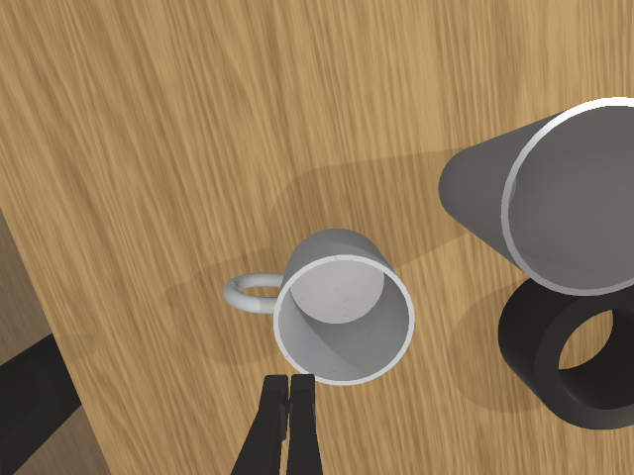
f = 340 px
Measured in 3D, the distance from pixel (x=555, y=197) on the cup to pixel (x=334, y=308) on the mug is 168 mm.
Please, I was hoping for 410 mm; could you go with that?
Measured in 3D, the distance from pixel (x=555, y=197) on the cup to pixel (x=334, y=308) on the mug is 168 mm.
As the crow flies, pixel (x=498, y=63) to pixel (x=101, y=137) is 285 mm.
